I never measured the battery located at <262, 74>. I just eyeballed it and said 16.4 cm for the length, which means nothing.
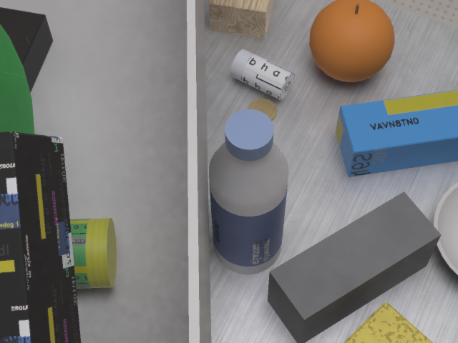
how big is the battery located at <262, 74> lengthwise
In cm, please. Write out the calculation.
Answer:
Distance from the camera ~ 69.7 cm
Opposite edges: (233, 60), (290, 87)
Apparent size = sqrt((290 - 233)**2 + (87 - 60)**2) = 63 px
Focal length ~ 820 px
True size = distance from the camera * apparent size / focal length = 69.7 * 63 / 820 = 5.4 cm
